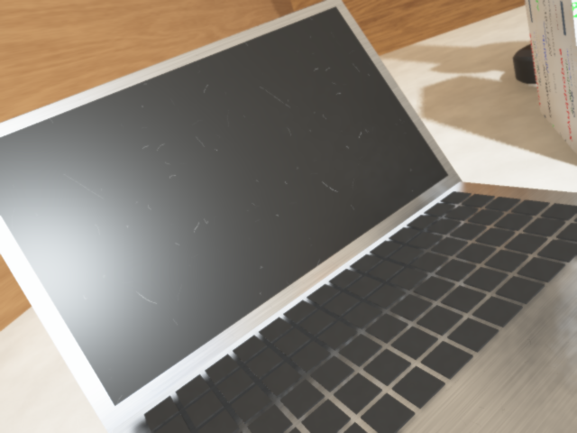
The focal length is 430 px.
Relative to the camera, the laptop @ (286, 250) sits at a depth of 28.5 cm.
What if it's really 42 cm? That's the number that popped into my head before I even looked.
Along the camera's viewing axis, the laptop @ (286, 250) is 28.5 cm out.
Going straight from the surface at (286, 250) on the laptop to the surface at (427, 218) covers 10.7 cm.
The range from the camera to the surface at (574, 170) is 32.1 cm.
